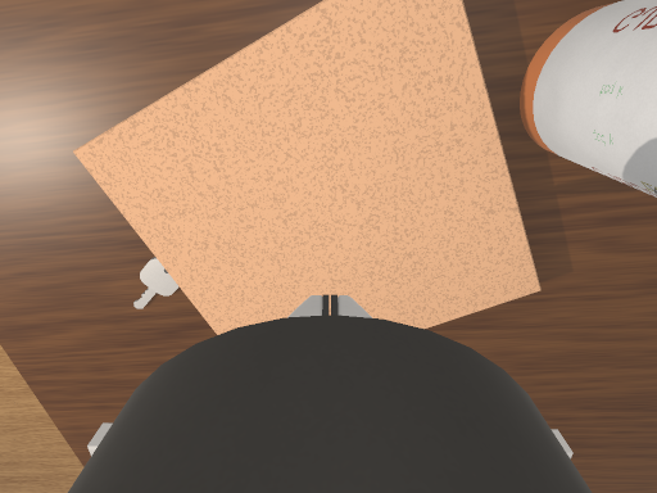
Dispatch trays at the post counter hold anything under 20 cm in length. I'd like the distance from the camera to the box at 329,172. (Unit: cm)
18.1 cm

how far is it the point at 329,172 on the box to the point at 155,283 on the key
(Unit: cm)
14.5 cm

